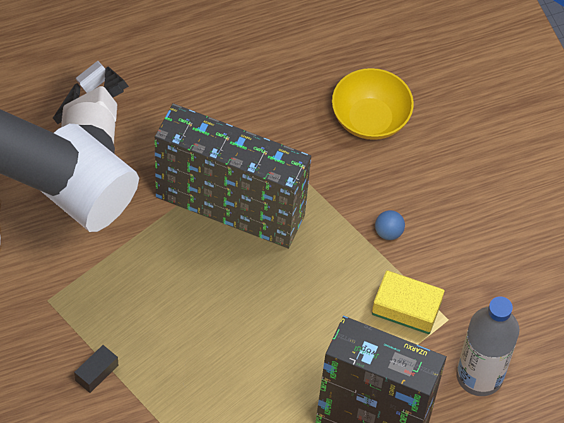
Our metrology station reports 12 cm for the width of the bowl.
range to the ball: 286 cm.
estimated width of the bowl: 12 cm.
